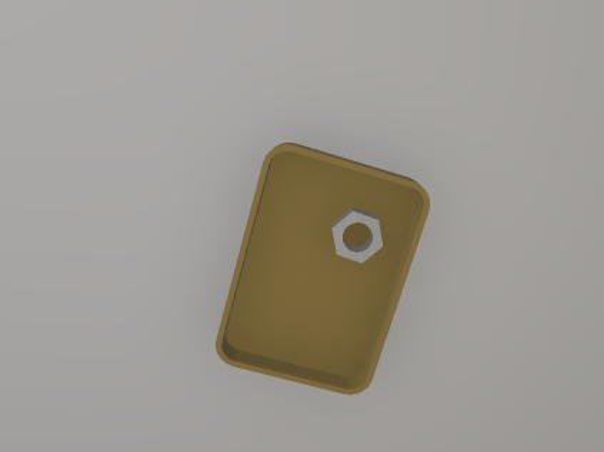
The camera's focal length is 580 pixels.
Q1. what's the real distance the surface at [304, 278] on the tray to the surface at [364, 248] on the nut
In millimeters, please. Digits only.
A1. 30

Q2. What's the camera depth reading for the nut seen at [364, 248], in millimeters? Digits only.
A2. 240

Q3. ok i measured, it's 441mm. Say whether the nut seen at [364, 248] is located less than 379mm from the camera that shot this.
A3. No

